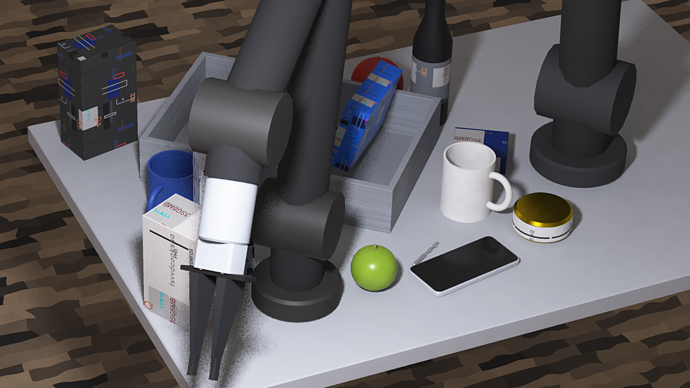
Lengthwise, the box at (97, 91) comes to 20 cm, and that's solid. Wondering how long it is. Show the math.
Physical size = 20.0 cm, as given
So the length is 20.0 cm.
